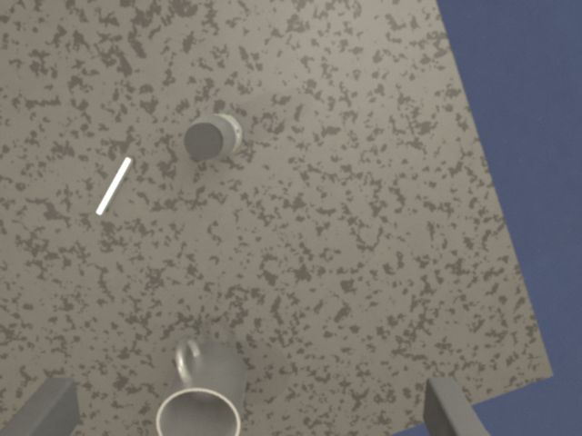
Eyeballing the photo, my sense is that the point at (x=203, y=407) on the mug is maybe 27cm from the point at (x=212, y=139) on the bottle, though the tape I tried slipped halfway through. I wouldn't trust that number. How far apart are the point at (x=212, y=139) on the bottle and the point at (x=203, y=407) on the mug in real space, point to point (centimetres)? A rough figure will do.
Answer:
approx. 37cm
